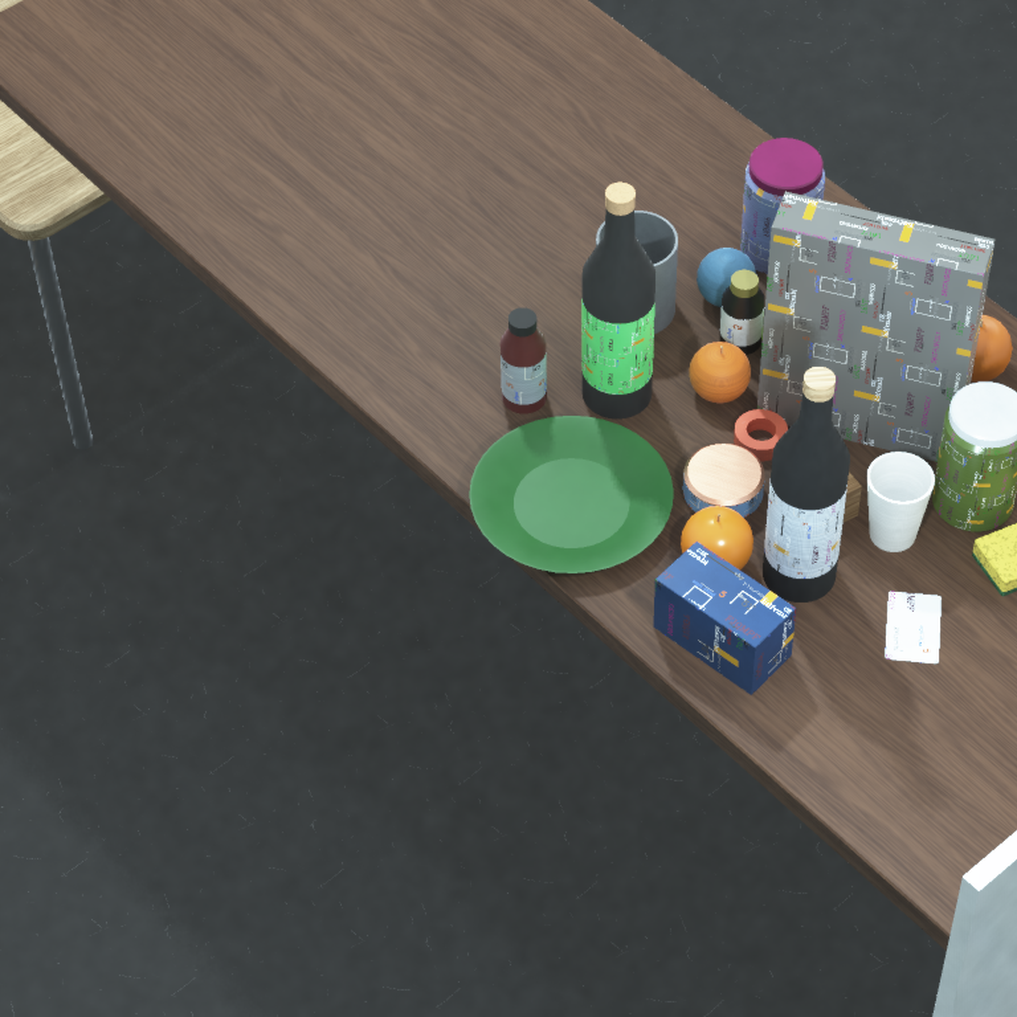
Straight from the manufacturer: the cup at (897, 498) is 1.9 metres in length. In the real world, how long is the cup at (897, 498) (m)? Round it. I think there's been a mix-up: it looks like 0.1 metres, not 1.9 metres.
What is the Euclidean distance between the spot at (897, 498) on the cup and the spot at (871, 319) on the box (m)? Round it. 0.2 metres.
